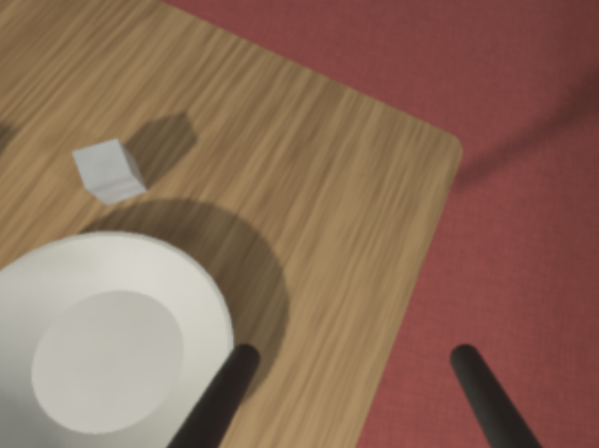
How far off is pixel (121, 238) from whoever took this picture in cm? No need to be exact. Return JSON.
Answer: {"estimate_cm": 25}
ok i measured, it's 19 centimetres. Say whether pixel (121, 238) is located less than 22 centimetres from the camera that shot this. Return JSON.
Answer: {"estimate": true}
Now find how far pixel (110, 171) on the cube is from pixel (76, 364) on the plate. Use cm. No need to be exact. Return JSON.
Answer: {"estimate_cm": 9}
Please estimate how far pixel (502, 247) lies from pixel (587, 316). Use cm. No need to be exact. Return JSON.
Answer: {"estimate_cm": 6}
